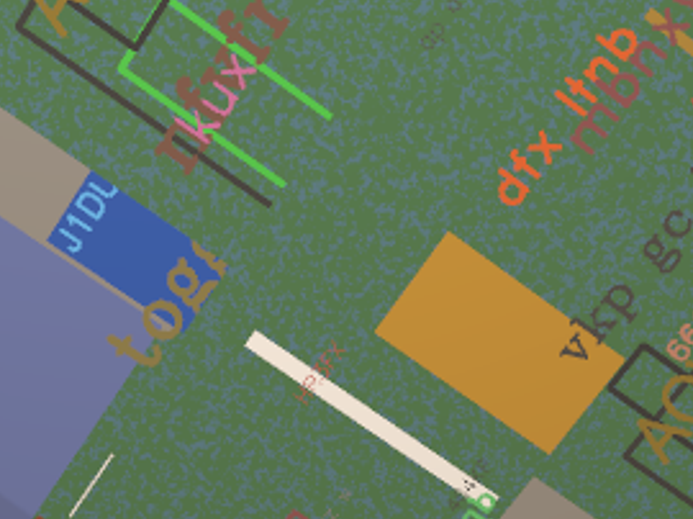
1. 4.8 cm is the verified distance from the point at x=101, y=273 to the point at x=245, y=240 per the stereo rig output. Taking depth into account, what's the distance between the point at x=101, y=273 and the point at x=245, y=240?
You said it's 4.8 cm.
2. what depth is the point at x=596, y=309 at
That's 39.4 cm.
